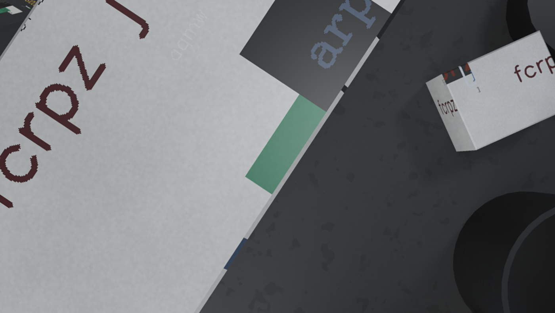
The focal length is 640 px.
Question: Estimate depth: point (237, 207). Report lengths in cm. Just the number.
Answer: 11.7

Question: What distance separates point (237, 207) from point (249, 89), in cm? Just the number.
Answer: 2.2

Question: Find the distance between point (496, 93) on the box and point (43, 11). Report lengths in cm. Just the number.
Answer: 29.9

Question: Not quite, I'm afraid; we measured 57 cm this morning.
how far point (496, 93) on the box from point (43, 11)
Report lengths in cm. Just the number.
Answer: 57

